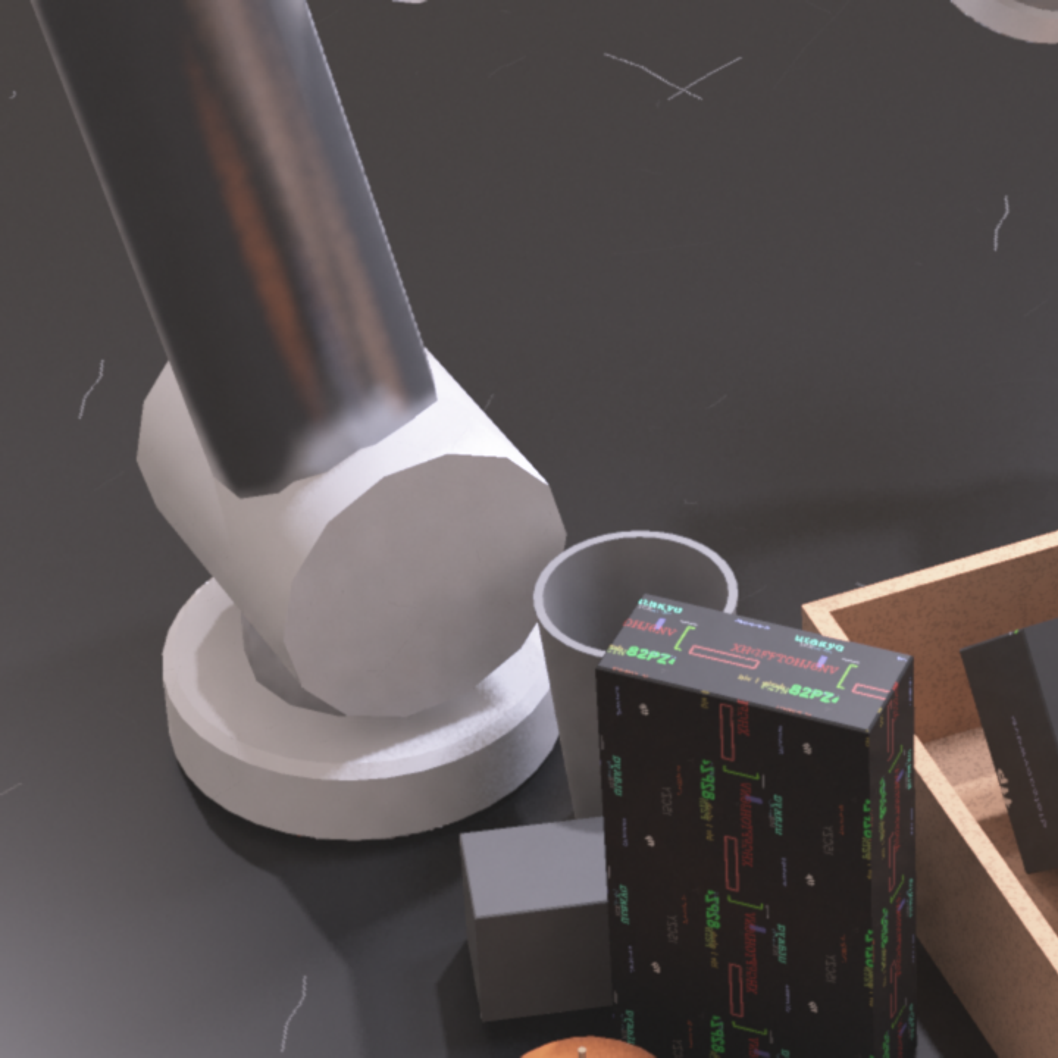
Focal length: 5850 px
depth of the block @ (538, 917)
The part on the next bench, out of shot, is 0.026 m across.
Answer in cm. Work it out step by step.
Real span ≈ 4.7 cm
Edge pixels: (466, 928), (607, 911)
Apparent span = sqrt((607 - 466)^2 + (928 - 911)^2) = 142 px
Distance = focal length * real span / apparent span = 5850 * 4.7 / 142 = 193.6 cm
